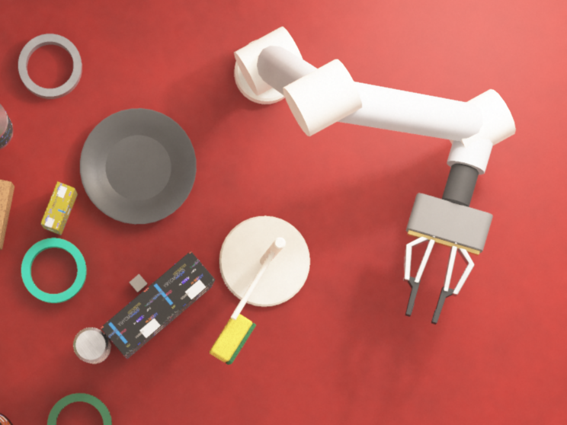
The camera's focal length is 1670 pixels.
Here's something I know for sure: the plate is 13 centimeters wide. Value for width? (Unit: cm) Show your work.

Physical span ≈ 13.0 cm (as stated)
No estimate is needed, so the answer is 13.0 cm.
